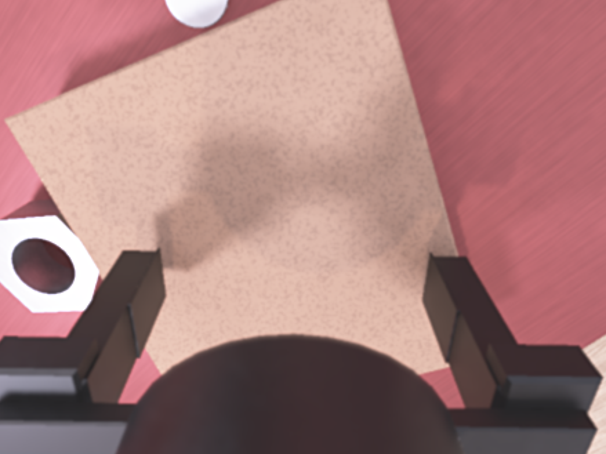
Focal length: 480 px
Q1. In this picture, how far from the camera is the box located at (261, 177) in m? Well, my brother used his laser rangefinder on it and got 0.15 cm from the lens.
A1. Roughly 0.148 meters. The 0.15 cm figure must have the wrong number or unit.

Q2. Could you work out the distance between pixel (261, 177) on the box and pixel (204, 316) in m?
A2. 0.057 meters

